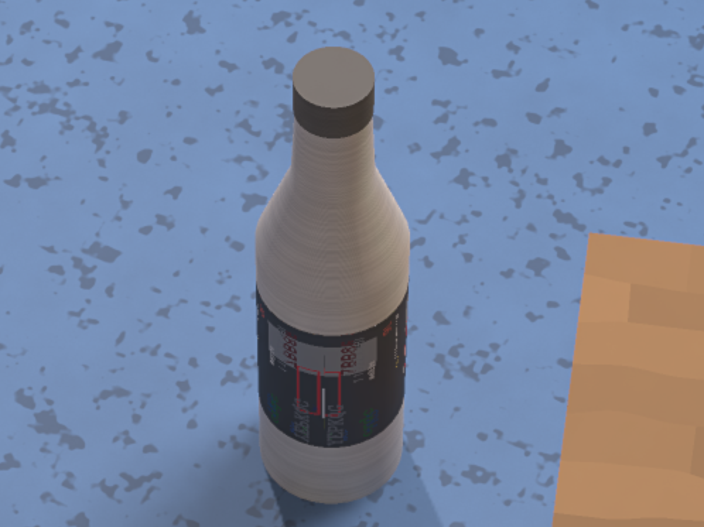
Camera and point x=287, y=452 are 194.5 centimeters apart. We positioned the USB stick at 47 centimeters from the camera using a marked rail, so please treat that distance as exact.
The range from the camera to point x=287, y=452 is 194.5 centimeters.
